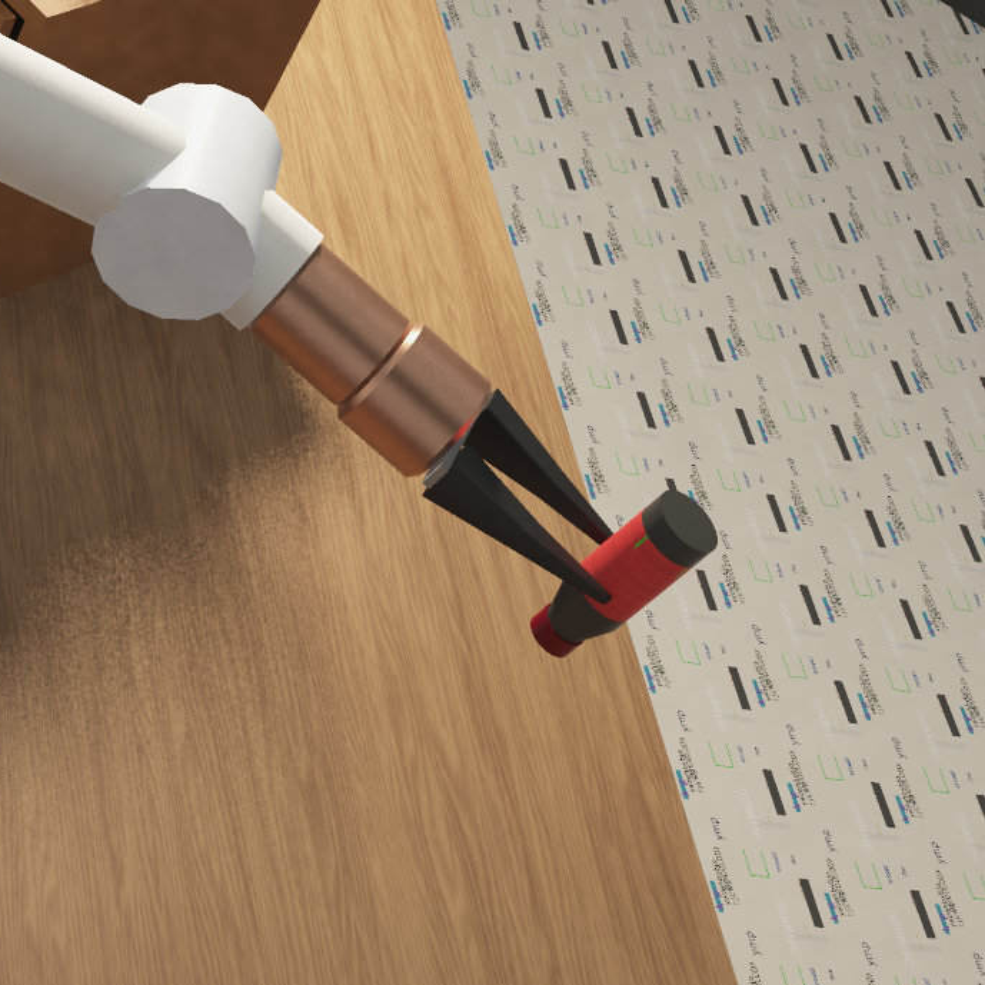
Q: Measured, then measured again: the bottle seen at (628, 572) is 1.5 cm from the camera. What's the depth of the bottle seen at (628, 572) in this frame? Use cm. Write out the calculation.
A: 1.5 cm can't be right, so I'll go by the picture.
Actual span ~ 12.4 cm
Edge pixels: (539, 644), (702, 509)
Span in the image = sqrt((702 - 539)**2 + (644 - 509)**2) = 212 px
Focal length ~ 2690 px
Distance = focal length * actual span / span in the image = 2690 * 12.4 / 212 = 157.3 cm
